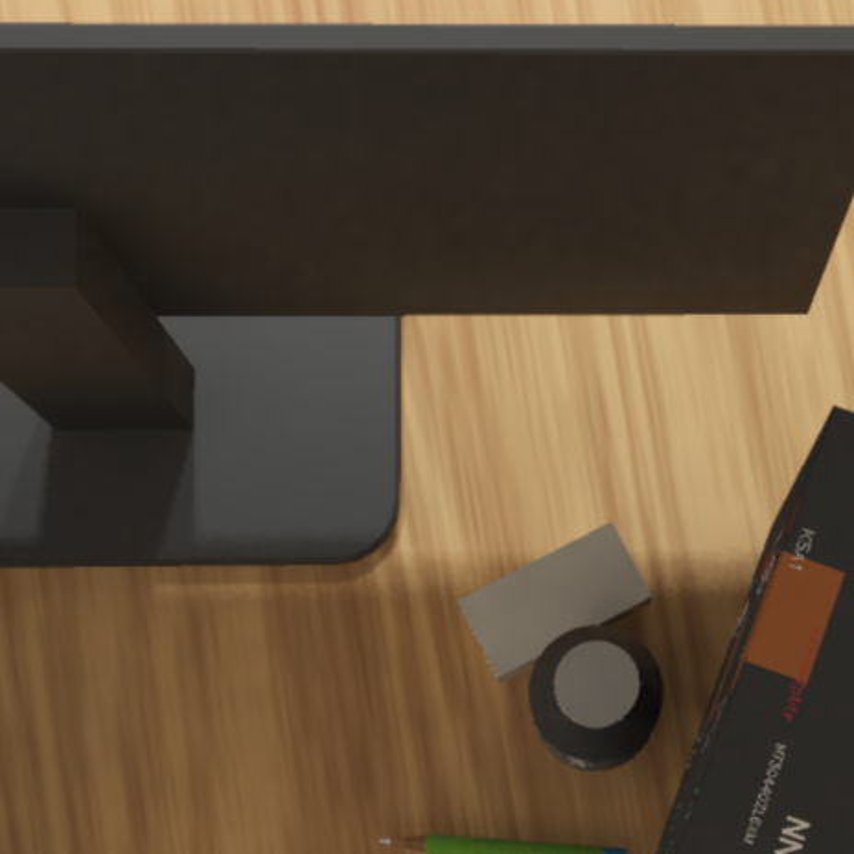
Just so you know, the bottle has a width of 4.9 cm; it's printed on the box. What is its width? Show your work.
Real size = 4.9 cm, as given
Answer: 4.9 cm
